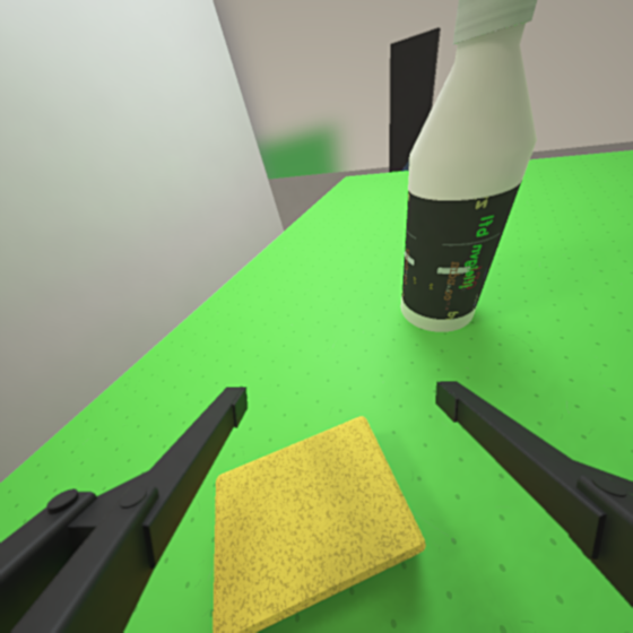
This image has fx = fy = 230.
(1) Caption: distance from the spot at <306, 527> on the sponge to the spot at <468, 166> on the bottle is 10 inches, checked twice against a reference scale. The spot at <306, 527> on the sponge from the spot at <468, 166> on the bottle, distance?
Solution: I'll go with the given 10 inches.
